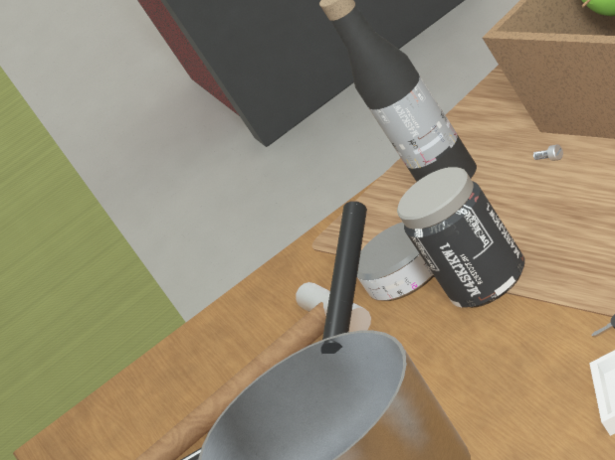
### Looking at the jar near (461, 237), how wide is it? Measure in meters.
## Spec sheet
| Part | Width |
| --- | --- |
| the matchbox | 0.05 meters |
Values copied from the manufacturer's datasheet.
0.08 meters

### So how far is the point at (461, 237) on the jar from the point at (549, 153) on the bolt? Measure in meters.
0.22 meters

